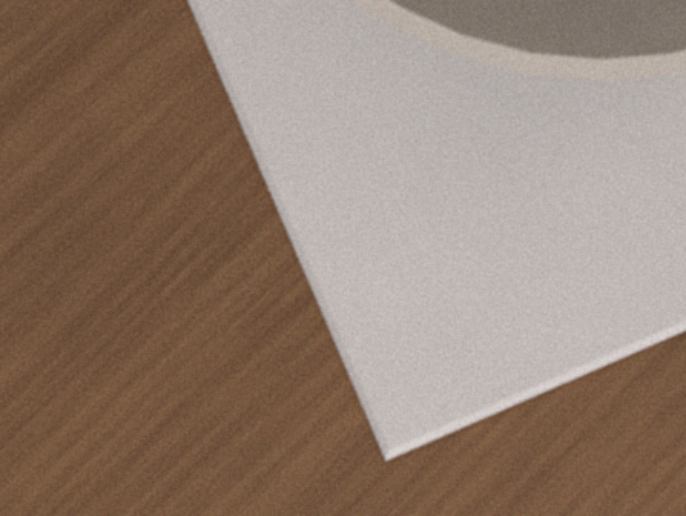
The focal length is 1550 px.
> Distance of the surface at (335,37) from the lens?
9.3 in
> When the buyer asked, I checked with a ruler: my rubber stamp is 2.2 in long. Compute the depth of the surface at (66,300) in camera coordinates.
18.8 in
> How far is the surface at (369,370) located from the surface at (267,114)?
1.6 in
